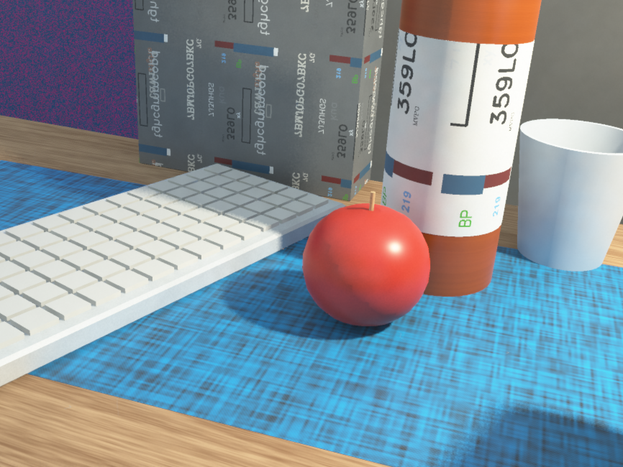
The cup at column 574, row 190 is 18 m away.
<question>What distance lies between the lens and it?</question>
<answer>Roughly 17.5 inches. The 18 m figure must have the wrong number or unit.</answer>
